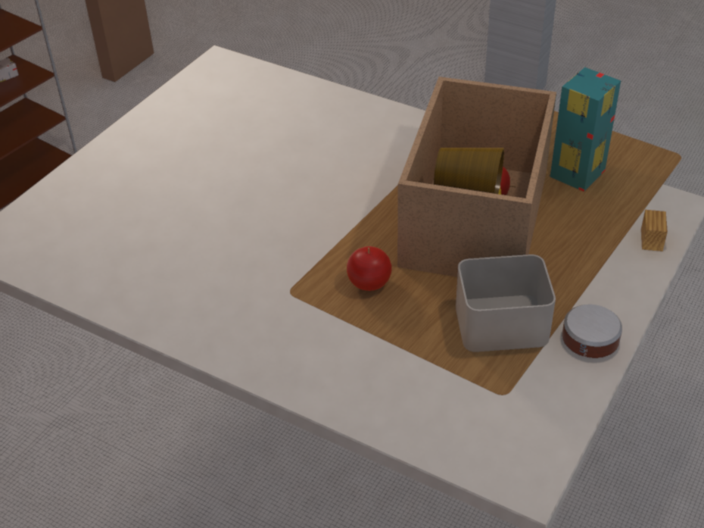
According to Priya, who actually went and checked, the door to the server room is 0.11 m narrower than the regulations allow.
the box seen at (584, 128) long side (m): 0.2
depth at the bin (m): 1.59
